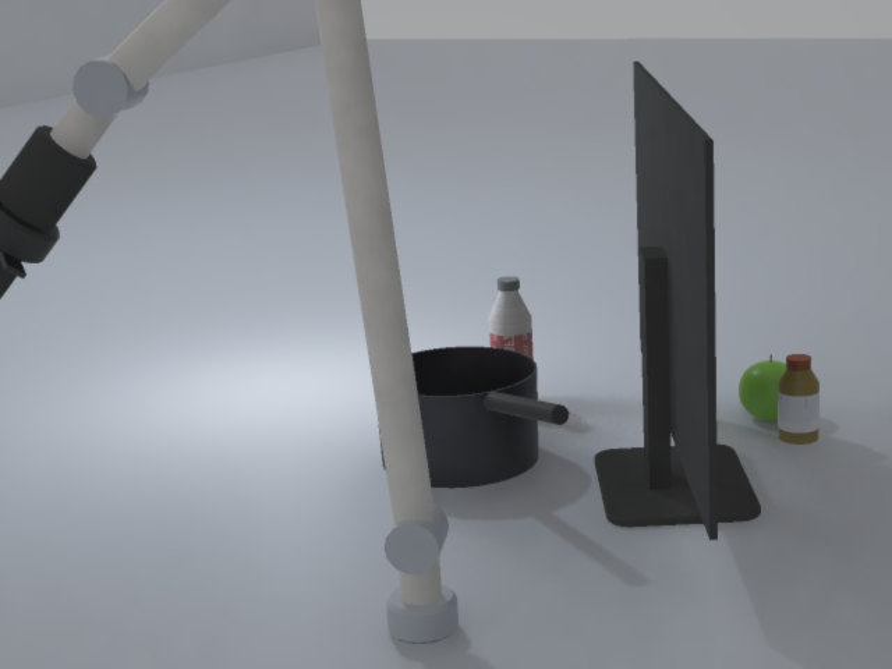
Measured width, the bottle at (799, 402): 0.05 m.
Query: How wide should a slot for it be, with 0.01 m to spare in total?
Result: 0.06 m
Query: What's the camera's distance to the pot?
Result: 1.86 m
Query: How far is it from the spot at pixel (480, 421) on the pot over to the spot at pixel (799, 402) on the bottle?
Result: 0.41 m
